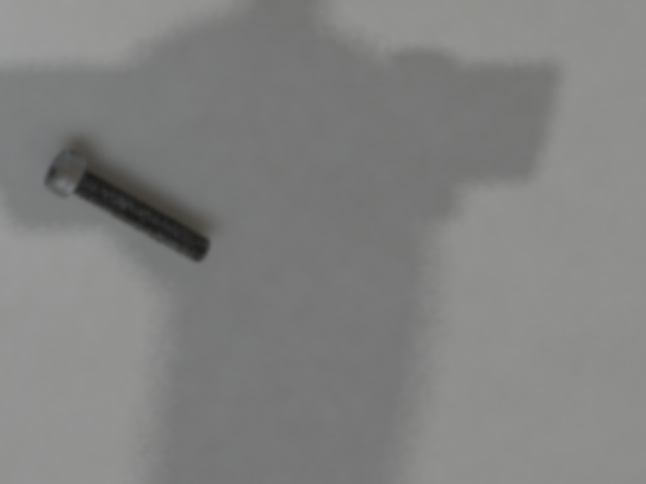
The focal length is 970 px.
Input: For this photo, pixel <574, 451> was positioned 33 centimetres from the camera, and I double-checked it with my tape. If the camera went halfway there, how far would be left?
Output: That would be 16.5 centimetres.
